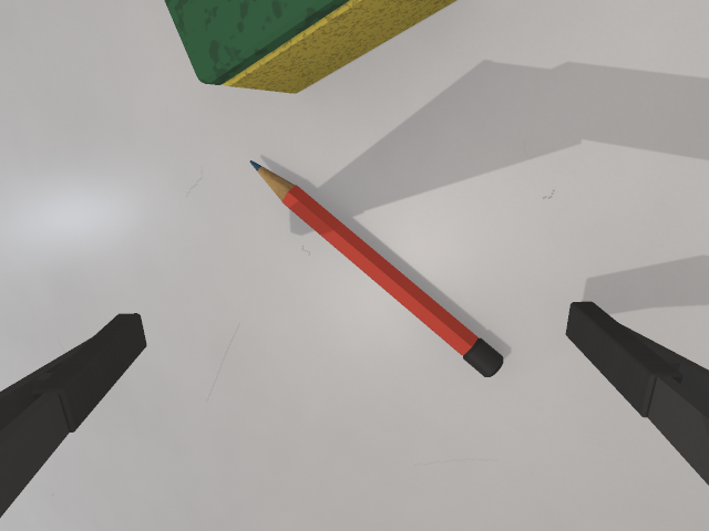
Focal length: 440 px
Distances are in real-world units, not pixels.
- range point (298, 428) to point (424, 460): 0.05m
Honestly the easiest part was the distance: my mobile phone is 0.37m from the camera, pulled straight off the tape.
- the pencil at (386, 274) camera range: 0.129m
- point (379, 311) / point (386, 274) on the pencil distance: 0.018m
